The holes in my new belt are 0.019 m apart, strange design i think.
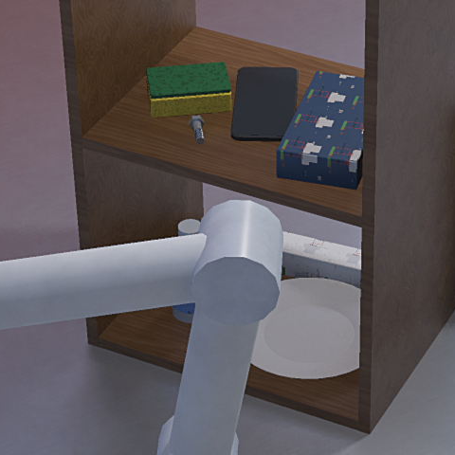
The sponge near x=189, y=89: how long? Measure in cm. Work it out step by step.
Distance ≈ 242.7 cm
Edge pixels: (148, 93), (230, 86)
Span in pixels = √((230 - 148)² + (93 - 86)²) = 82 px
Focal length ≈ 2060 px
Actual span = distance · span in pixels / focal length = 242.7 · 82 / 2060 = 9.7 cm
